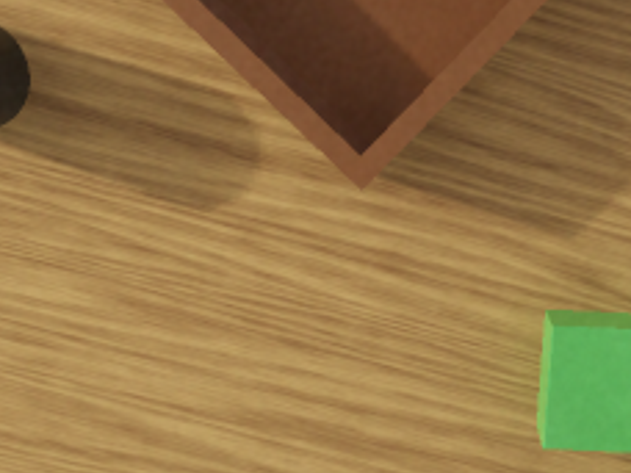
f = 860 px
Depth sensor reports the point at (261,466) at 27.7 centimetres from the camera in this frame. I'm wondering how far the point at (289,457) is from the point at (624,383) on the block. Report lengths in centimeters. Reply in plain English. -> Straight-line distance, the point at (624,383) on the block to the point at (289,457): 10.7 centimetres.
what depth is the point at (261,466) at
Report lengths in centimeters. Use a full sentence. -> The distance between the lens and the point at (261,466) is 27.7 centimetres.
